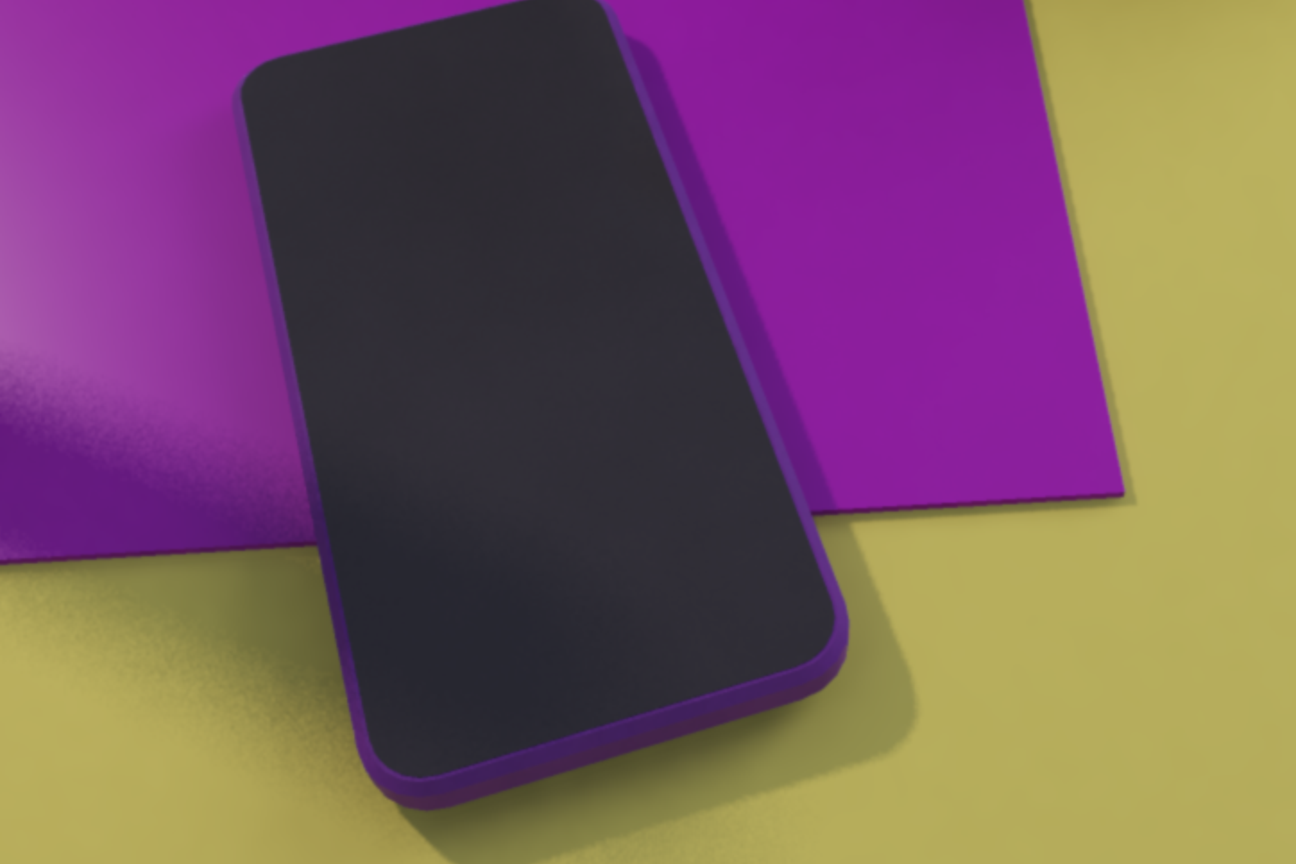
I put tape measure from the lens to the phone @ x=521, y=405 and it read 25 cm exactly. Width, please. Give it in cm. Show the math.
Distance from the camera ≈ 25.0 cm (as stated)
Edges: (299, 451), (734, 318)
Span in the image = √((734 - 299)² + (451 - 318)²) = 455 px
Focal length ≈ 1670 px
True span = distance from the camera · span in the image / focal length = 25.0 · 455 / 1670 = 6.8 cm
